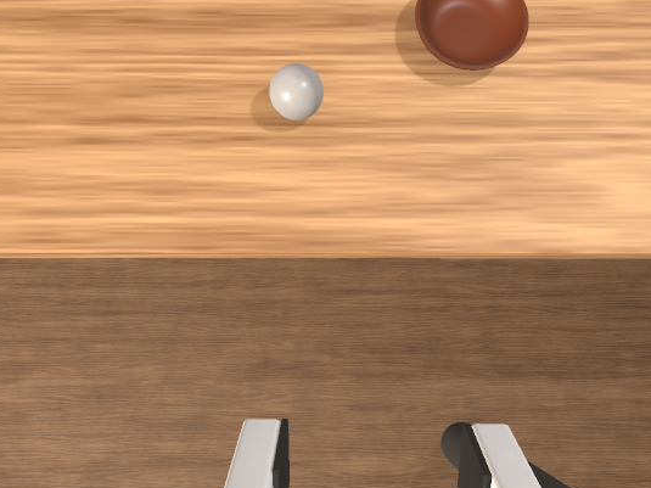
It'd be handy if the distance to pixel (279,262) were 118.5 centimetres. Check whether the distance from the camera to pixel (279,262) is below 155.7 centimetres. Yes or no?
Yes.
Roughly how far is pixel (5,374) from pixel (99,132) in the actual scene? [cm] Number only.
93.5
